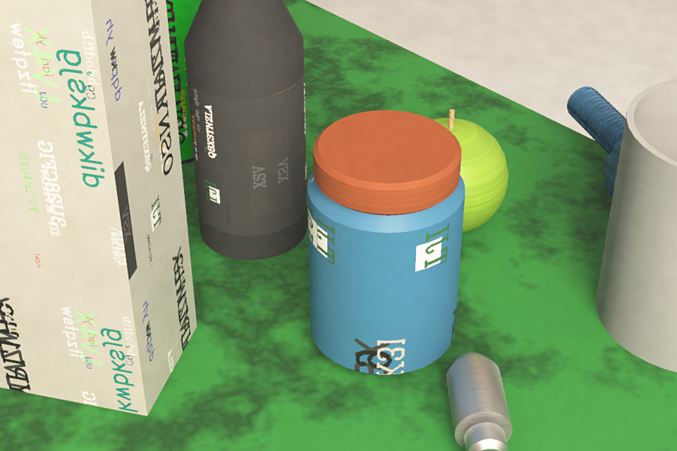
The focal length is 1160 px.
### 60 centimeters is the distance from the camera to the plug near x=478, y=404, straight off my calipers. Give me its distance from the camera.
60 centimeters.

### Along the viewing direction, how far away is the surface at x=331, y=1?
~340.5 centimeters.

